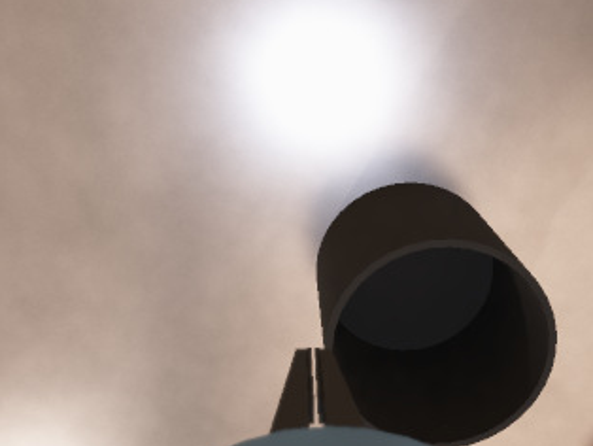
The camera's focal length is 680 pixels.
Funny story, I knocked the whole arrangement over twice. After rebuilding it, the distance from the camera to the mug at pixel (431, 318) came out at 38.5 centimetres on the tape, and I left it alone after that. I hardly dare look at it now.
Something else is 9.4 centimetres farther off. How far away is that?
47.9 centimetres
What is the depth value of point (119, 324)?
38.8 centimetres
